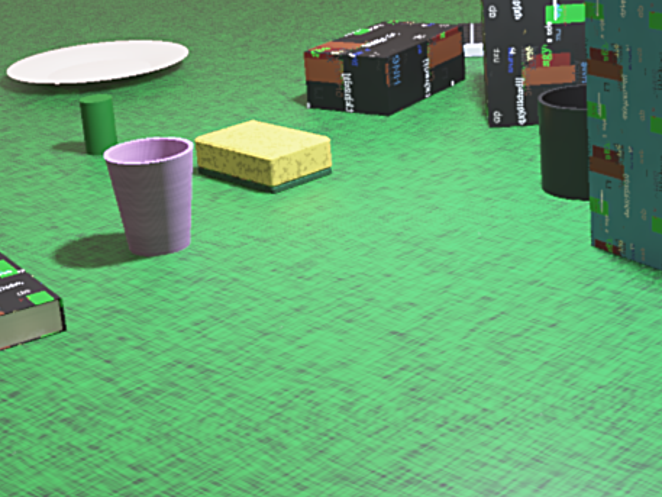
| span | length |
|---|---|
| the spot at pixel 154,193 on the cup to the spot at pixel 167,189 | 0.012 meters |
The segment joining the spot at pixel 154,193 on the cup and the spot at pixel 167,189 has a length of 0.012 meters.
